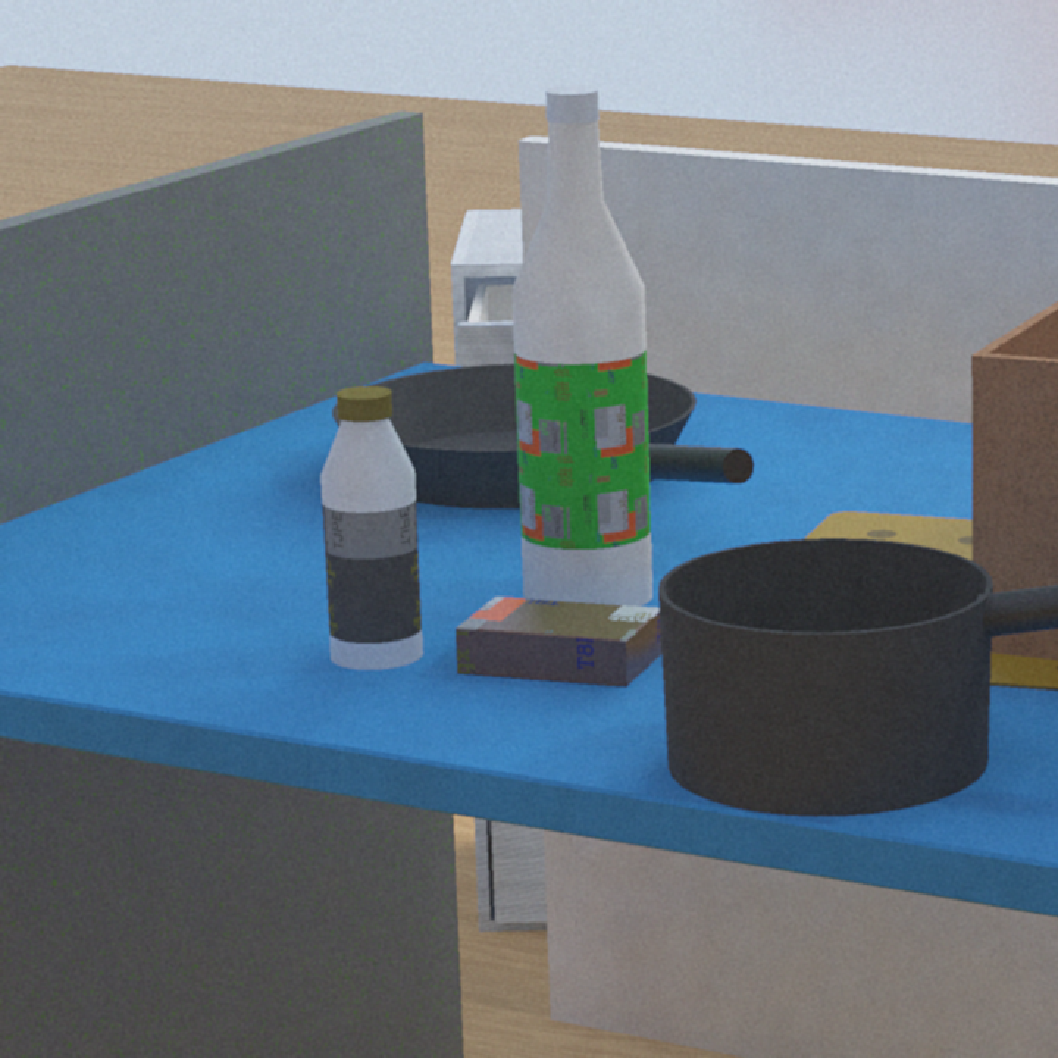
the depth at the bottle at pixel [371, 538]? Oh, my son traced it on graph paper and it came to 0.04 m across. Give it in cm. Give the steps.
Real span ≈ 4.0 cm, as given
Edge pixels: (323, 530), (416, 525)
Span in the image = √((416 − 323)² + (530 − 525)²) = 93 px
Focal length ≈ 3730 px
Depth = focal length × real span / span in the image = 3730 × 4.0 / 93 = 160.4 cm
